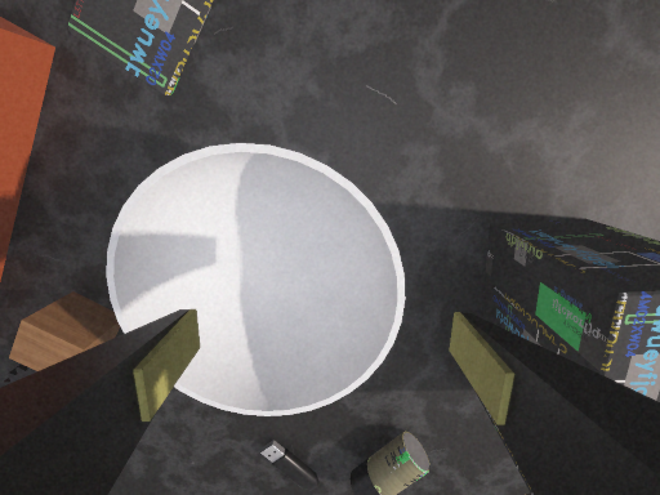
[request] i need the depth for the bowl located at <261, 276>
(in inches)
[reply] 7.2 in
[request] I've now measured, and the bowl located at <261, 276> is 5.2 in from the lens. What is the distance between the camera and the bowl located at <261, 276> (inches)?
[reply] 5.2 in
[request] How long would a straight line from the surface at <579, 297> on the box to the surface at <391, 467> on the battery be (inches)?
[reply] 4.6 in
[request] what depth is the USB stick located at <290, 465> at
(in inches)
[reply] 6.3 in
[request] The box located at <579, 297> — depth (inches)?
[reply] 3.1 in
